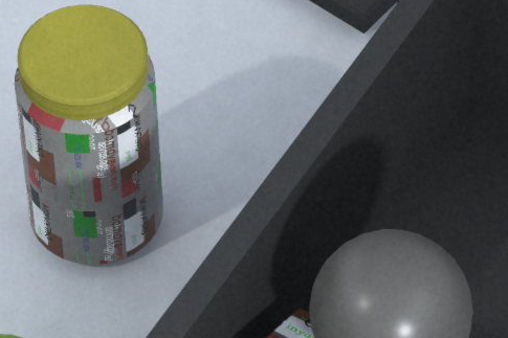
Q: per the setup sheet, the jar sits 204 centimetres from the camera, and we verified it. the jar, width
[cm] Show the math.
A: Distance ≈ 204.0 cm, as given
Edges: (21, 141), (157, 127)
Apparent span = √((157 - 21)² + (141 - 127)²) = 137 px
Focal length ≈ 3370 px
Actual span = distance · apparent span / focal length = 204.0 · 137 / 3370 = 8.3 cm
